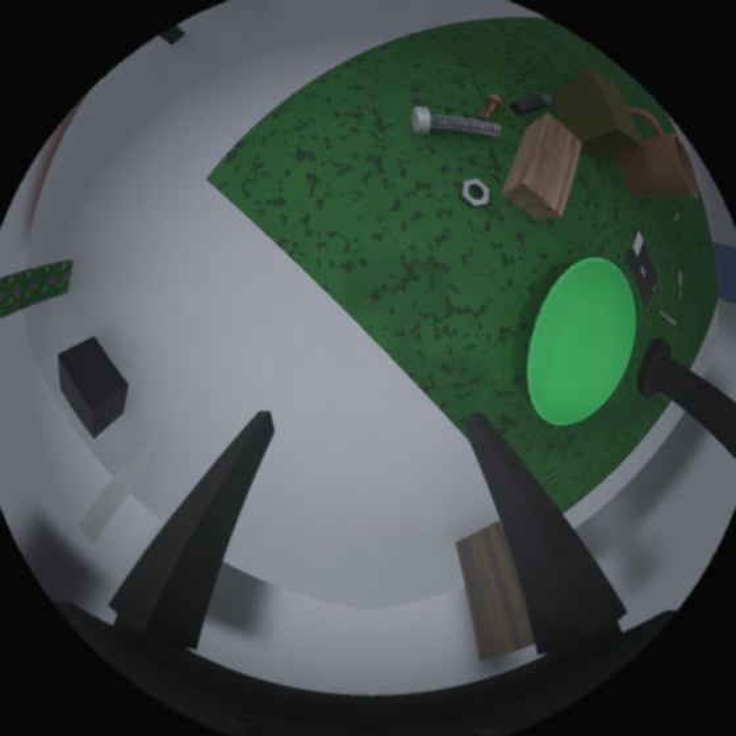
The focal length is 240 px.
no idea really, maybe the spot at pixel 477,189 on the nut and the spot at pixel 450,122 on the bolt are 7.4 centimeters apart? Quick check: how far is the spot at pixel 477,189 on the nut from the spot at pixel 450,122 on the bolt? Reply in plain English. The spot at pixel 477,189 on the nut and the spot at pixel 450,122 on the bolt are 5.5 centimeters apart.
